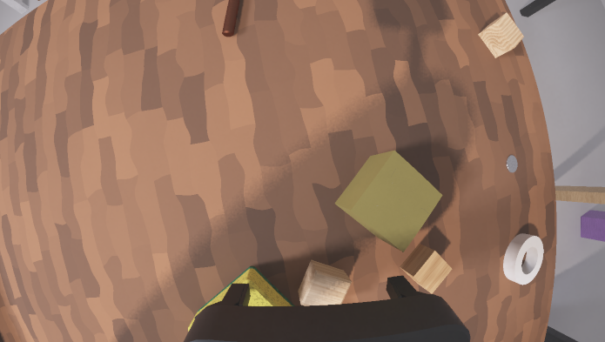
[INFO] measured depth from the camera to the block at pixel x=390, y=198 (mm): 176
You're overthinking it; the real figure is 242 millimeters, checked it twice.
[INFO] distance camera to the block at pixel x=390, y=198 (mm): 242
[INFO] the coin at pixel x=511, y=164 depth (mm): 331
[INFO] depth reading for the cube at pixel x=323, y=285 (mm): 261
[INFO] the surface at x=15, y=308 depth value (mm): 249
